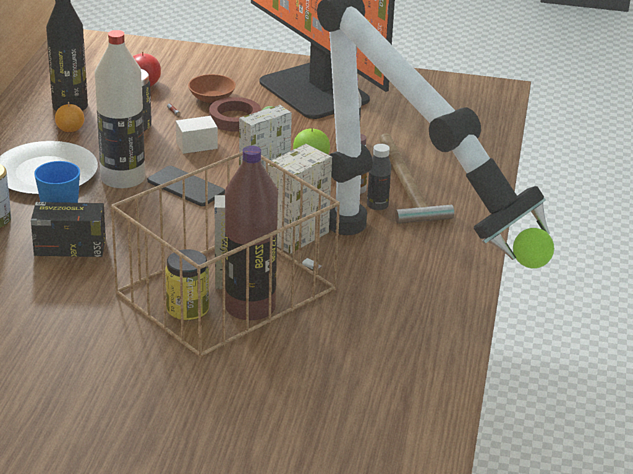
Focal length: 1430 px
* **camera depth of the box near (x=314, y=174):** 8.4 ft
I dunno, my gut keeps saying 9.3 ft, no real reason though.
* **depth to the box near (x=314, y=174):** 8.4 ft
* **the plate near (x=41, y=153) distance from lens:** 9.4 ft
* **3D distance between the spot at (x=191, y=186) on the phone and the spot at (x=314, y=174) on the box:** 1.1 ft
